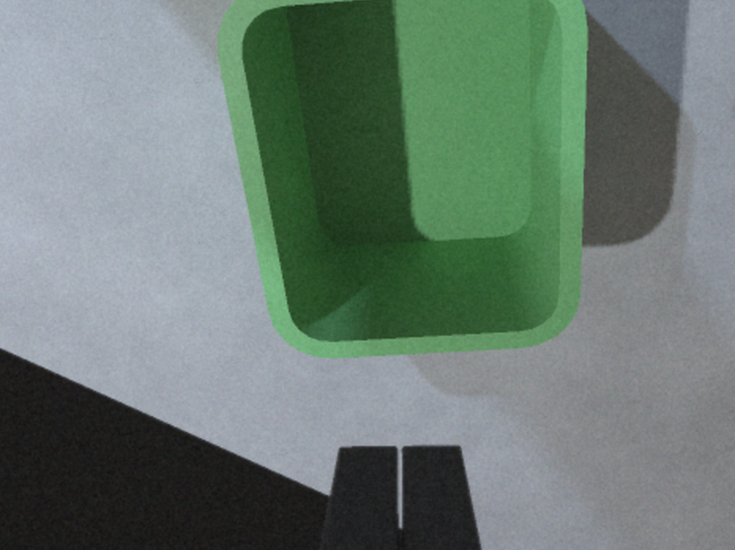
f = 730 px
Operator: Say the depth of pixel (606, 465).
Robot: 36.8 cm
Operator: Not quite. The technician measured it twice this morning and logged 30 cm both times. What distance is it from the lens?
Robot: 30 cm
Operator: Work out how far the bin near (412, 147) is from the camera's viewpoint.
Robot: 23.7 cm
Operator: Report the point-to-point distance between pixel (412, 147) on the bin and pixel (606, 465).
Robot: 16.1 cm
